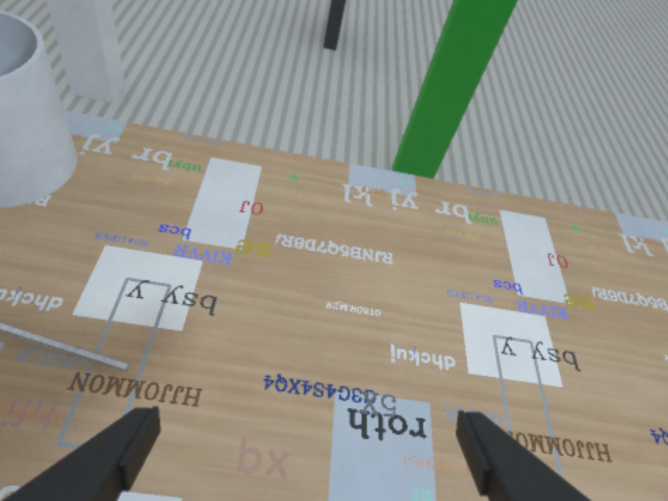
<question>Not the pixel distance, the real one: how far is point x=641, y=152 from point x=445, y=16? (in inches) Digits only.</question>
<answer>45</answer>
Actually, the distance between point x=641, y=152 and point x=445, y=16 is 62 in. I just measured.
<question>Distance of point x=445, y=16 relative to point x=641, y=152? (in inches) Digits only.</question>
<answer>62</answer>
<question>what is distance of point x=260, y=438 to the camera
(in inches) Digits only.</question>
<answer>13.1</answer>
